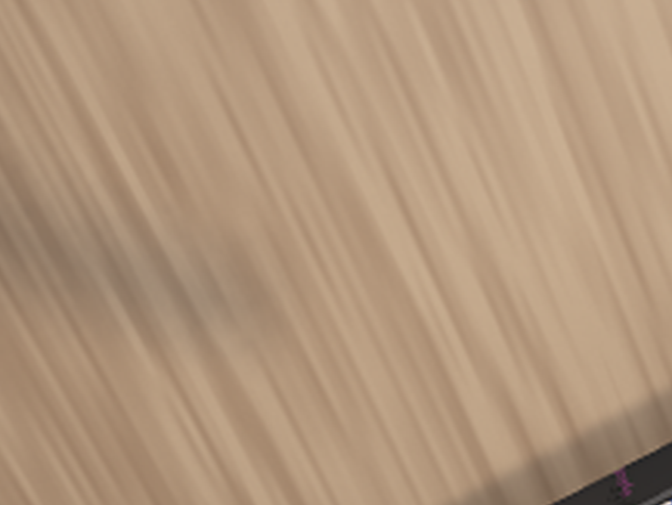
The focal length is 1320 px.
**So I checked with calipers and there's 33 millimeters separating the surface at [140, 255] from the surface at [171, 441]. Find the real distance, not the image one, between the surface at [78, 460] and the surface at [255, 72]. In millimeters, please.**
73 millimeters

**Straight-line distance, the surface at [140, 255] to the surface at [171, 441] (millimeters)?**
You said it's 33 millimeters.

